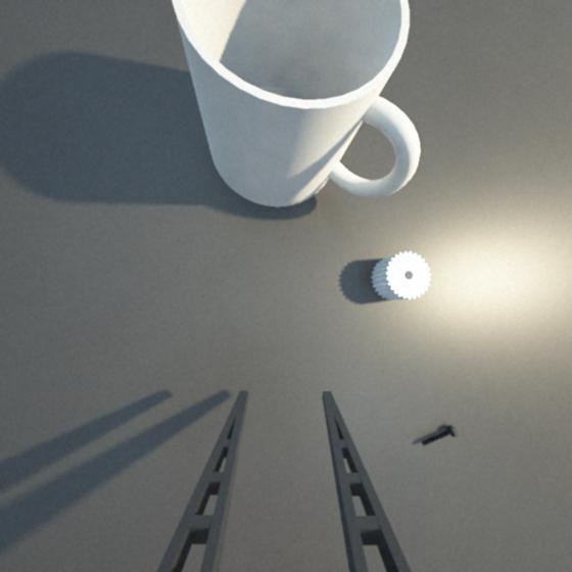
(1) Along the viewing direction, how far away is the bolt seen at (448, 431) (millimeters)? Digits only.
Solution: 173
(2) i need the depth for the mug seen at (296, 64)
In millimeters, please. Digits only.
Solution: 160
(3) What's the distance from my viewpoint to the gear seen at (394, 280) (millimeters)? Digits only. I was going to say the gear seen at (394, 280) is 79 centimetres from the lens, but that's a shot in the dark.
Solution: 160
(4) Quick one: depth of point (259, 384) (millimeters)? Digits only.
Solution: 163
